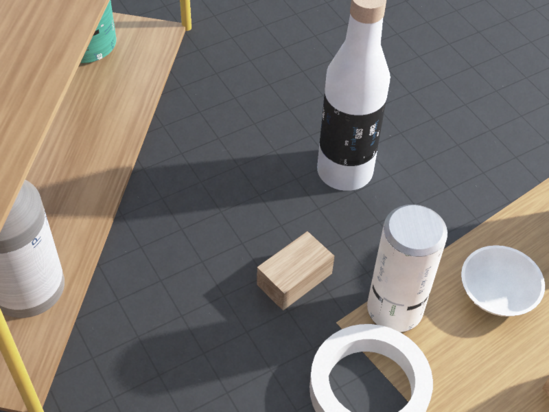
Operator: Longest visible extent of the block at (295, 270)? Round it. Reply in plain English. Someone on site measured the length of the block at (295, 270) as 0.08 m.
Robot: 0.08 m end to end.
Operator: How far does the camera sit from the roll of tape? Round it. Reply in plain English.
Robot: That's 0.9 m.
